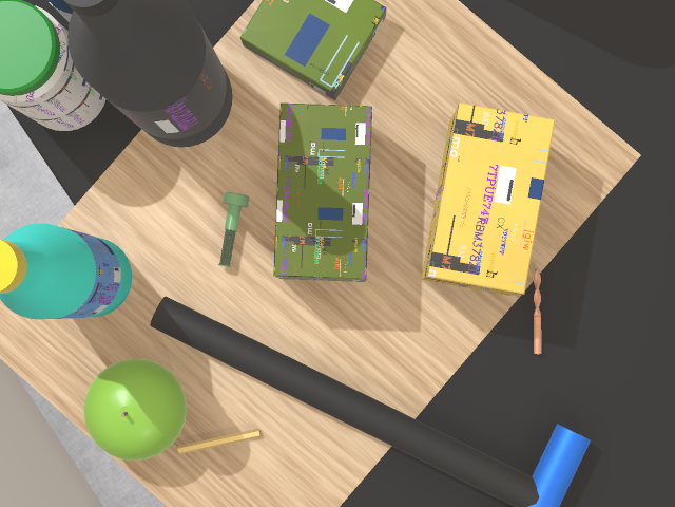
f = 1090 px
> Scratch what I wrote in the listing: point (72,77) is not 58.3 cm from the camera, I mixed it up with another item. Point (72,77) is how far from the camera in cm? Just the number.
72.4
